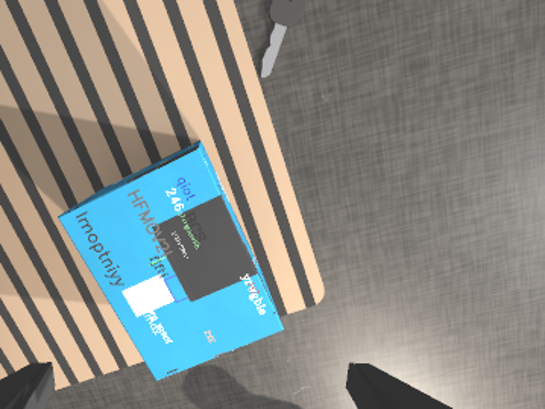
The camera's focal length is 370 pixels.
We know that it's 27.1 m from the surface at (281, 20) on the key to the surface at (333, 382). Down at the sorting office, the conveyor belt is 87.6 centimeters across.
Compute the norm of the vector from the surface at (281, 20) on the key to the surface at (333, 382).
I think there's been a mix-up: it looks like 27.1 centimeters, not 27.1 m.
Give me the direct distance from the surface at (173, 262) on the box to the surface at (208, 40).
Somewhere around 14.5 centimeters.
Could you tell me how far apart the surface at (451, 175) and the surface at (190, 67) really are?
Estimated: 19.2 centimeters.
